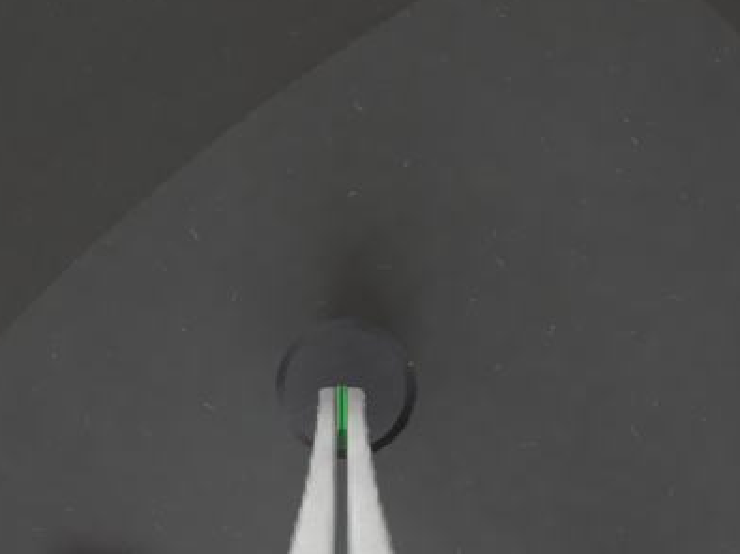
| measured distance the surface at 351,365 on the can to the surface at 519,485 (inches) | 7.2 |
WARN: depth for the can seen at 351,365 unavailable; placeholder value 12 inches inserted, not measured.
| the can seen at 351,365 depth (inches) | 7 |
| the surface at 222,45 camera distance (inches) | 55.9 |
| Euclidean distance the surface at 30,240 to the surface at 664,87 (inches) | 65.7 |
